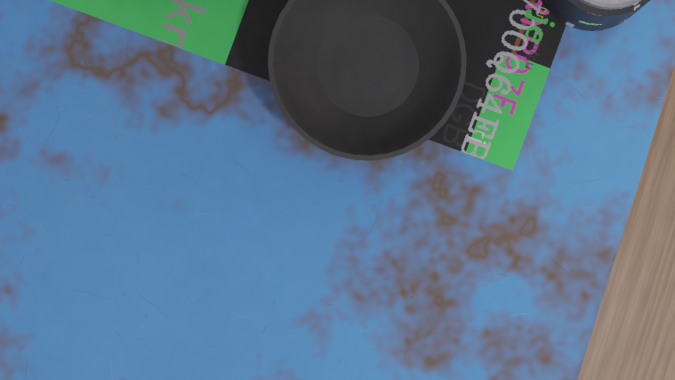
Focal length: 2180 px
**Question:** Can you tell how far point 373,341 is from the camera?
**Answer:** About 4.2 ft

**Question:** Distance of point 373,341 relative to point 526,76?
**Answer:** About 0.6 ft

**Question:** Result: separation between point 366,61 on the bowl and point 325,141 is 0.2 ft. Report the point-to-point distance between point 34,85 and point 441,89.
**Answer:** About 0.8 ft

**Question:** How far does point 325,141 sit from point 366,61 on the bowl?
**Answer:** 0.2 ft

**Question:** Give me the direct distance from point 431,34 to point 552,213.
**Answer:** About 0.4 ft

